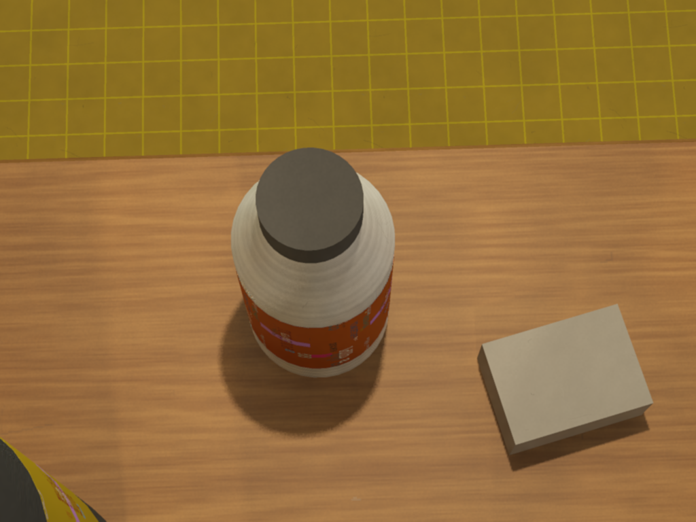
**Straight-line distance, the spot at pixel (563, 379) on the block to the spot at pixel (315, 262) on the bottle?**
Looks like 122 millimetres.

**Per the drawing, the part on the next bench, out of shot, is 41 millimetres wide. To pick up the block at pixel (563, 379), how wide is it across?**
Just about 51 millimetres.

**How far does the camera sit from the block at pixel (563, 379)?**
Its depth is about 518 millimetres.

